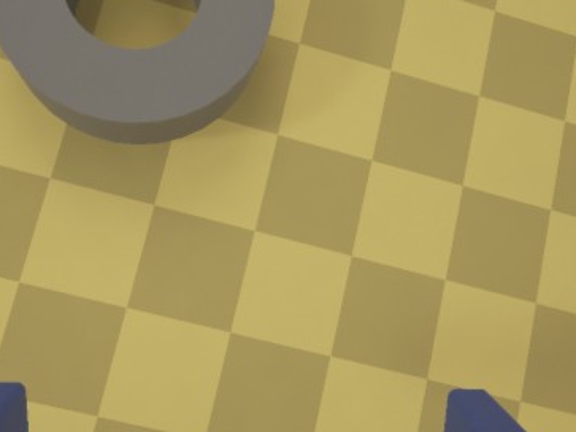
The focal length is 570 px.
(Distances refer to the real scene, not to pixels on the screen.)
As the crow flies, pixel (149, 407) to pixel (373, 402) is 5.6 cm.
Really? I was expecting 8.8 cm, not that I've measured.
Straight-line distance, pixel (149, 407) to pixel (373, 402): 5.6 cm.
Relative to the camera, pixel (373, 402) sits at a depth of 14.8 cm.
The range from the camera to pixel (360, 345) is 14.9 cm.
